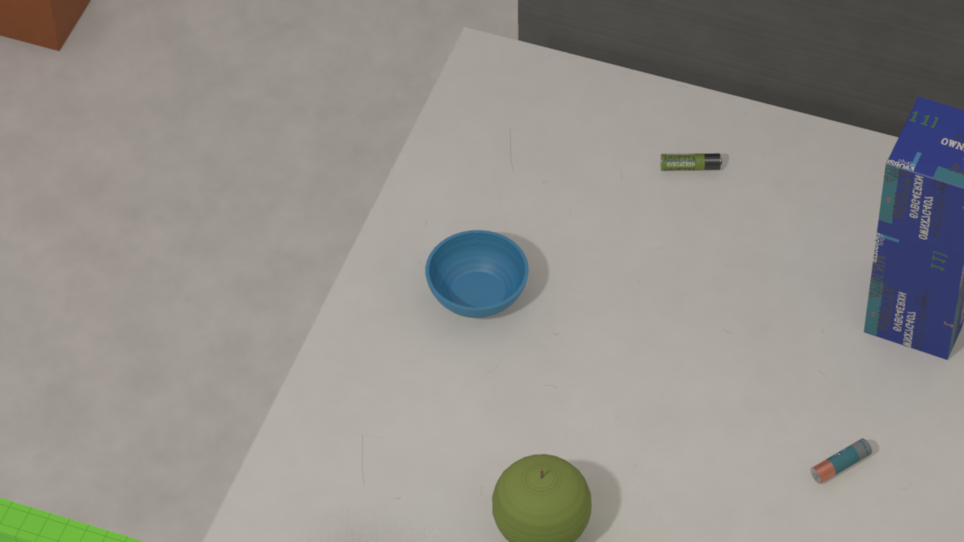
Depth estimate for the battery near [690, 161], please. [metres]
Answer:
The distance between the lens and the battery near [690, 161] is 2.56 meters.
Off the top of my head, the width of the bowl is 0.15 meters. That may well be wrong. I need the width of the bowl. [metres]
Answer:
Edge to edge, the bowl spans 0.08 meters.
